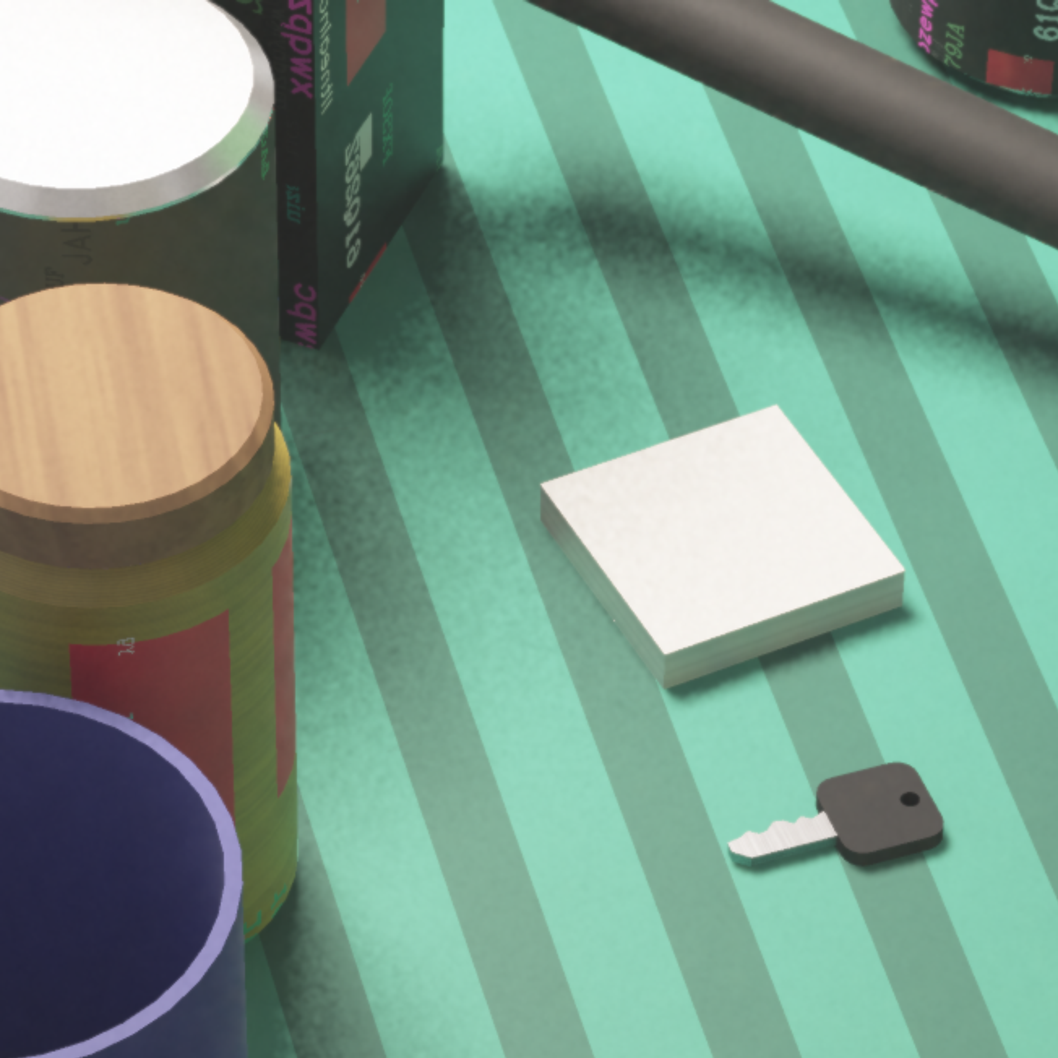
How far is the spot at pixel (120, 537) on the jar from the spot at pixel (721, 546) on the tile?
7.6 inches

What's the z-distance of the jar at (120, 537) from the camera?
42.9 inches

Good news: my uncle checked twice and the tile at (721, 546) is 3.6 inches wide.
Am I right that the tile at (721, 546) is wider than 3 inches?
Yes

